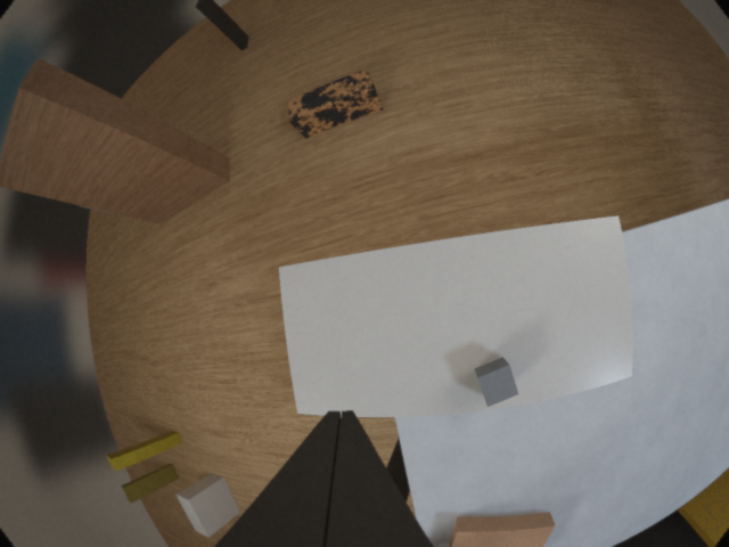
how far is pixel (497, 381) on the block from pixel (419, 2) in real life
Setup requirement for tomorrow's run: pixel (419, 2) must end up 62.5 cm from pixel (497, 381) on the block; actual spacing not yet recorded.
Around 243.2 cm.
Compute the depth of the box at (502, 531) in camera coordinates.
Around 26.6 cm.
